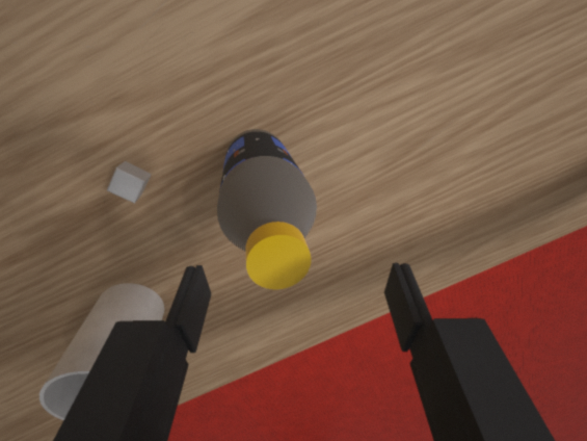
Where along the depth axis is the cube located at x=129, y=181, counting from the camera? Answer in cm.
25.7 cm.
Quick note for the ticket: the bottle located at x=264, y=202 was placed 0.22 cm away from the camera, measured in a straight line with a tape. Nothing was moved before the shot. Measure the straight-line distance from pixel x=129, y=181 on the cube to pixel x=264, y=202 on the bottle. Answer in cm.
17.4 cm.
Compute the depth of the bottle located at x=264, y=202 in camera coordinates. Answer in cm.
About 14.8 cm, going by the photo. Is 0.22 cm a typo?
